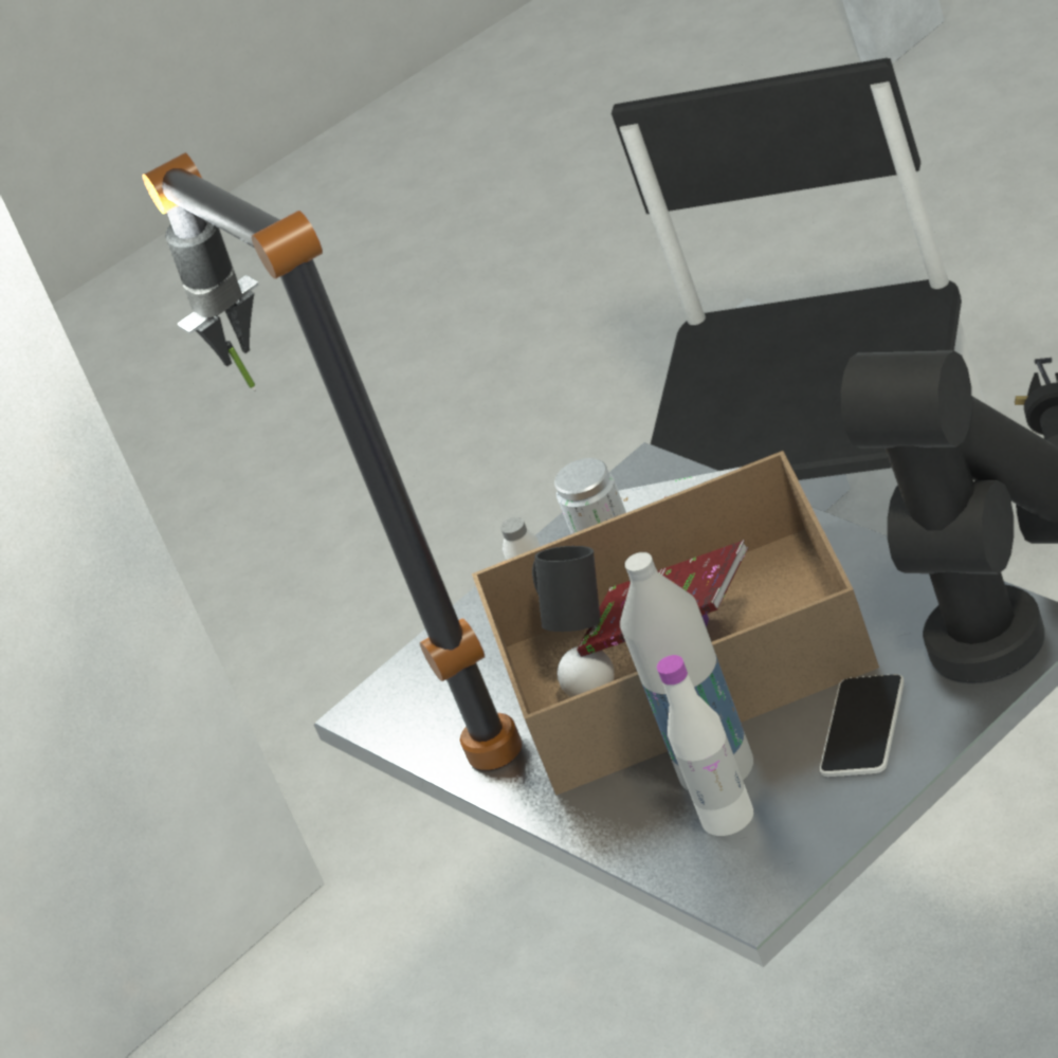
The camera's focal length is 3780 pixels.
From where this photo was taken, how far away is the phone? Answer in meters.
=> 4.26 meters.
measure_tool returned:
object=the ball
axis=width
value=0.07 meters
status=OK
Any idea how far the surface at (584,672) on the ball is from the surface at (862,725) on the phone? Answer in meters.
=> 0.37 meters.
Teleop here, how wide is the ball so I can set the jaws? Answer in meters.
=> 0.07 meters.
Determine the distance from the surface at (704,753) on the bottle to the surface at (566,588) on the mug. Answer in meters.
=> 0.38 meters.
